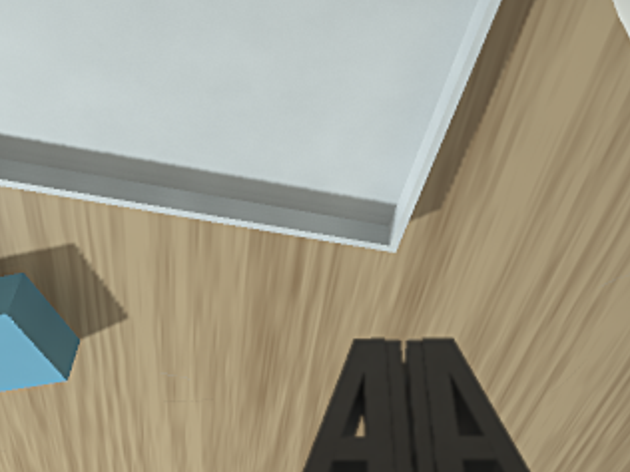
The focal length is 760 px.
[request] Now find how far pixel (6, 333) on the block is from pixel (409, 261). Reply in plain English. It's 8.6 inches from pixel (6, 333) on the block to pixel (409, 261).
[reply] It's 8.6 inches.
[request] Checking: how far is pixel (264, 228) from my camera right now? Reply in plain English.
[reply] The depth is 14.3 inches.
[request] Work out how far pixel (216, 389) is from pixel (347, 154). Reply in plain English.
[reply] 8.4 inches
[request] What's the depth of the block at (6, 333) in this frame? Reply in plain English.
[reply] The camera is 16.1 inches from the block at (6, 333).
